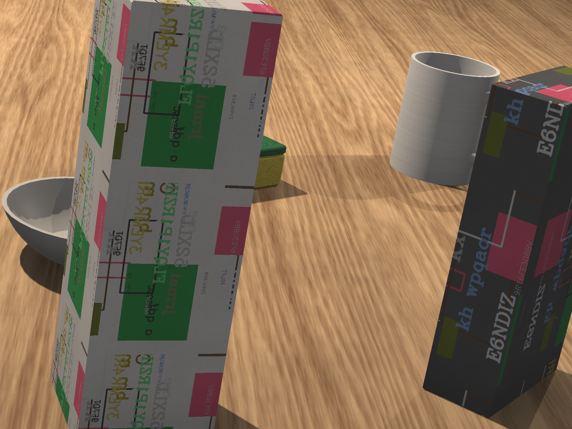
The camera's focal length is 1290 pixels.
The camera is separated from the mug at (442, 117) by 1049 mm.
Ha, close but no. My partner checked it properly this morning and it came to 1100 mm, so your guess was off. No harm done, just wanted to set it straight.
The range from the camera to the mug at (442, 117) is 1100 mm.
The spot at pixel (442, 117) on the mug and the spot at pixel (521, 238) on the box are 419 mm apart.
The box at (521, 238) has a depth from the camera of 692 mm.
